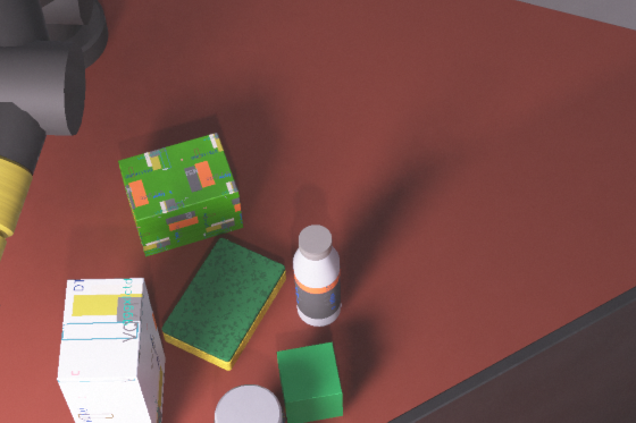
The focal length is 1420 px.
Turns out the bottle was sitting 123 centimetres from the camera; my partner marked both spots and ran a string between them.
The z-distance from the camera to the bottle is 123 centimetres.
